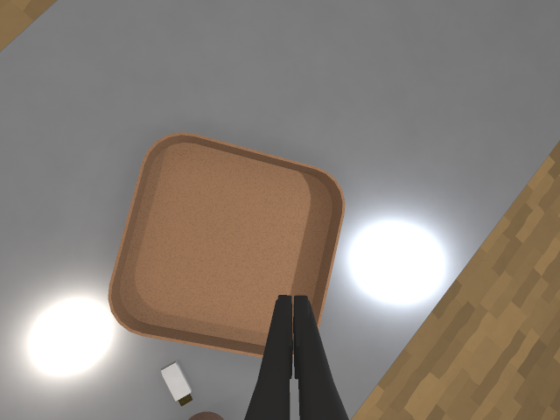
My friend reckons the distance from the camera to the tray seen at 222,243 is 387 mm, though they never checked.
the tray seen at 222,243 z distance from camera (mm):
454
